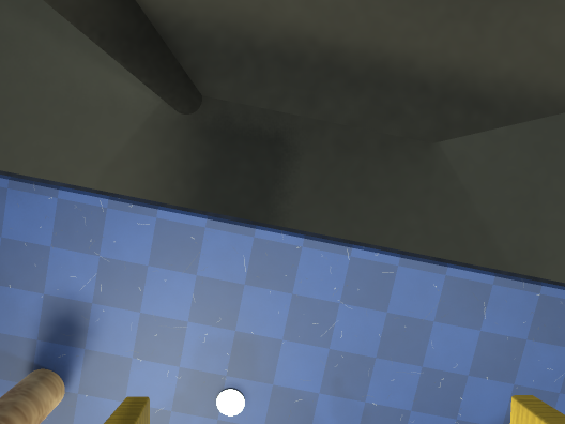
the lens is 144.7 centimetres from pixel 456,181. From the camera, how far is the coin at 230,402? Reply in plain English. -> The distance from the camera to the coin at 230,402 is 31.8 centimetres.
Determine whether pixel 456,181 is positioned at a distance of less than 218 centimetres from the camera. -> yes
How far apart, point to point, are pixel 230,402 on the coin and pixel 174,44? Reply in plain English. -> The vector from pixel 230,402 on the coin to pixel 174,44 has a length of 76 centimetres.
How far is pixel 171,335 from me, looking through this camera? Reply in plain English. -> Pixel 171,335 sits 31.5 centimetres from the camera.
